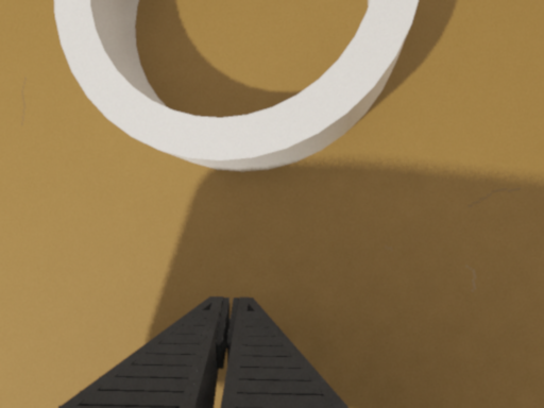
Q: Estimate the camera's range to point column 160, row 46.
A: 0.125 m
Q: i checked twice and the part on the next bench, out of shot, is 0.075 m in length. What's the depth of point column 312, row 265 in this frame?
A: 0.114 m
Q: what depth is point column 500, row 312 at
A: 0.106 m
